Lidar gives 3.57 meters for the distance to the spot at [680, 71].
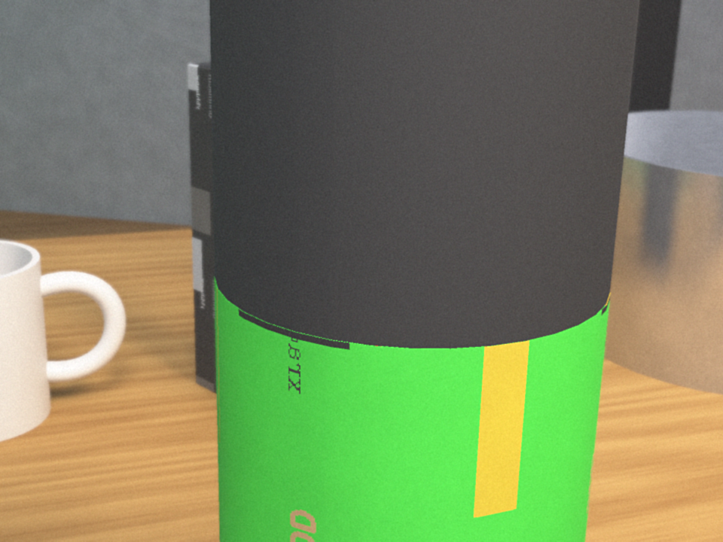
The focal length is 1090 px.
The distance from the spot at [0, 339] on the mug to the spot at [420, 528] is 0.374 meters.
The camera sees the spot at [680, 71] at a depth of 3.57 meters.
